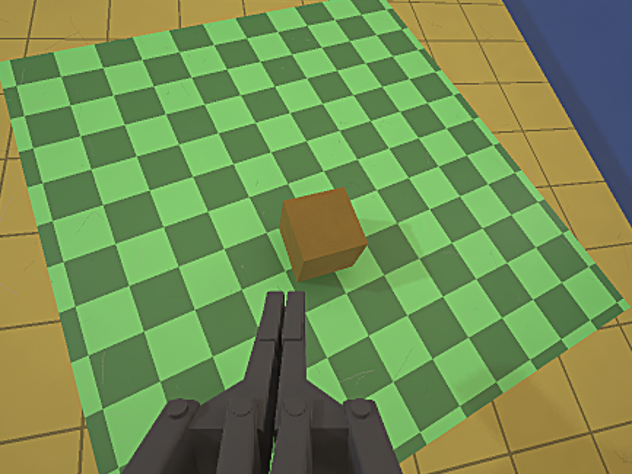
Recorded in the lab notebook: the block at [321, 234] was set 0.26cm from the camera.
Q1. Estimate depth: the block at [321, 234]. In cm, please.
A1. That 0.26cm doesn't fit this picture. I'd estimate 20.3cm.

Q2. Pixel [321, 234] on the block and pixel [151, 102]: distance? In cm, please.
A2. 16.4cm

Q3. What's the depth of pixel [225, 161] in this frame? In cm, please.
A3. 25.6cm

